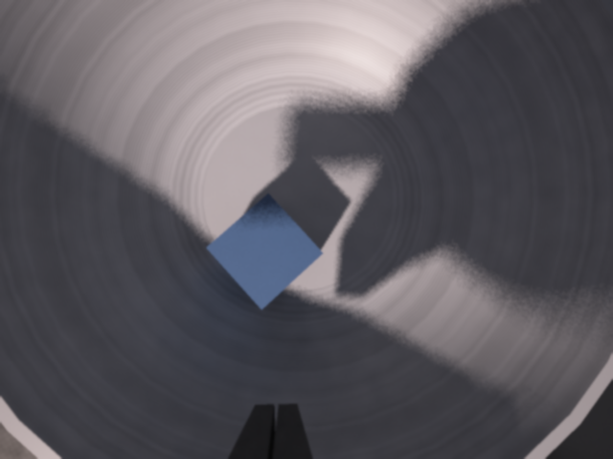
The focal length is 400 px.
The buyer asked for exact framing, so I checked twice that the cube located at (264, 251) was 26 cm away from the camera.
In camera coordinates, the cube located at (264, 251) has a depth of 26 cm.
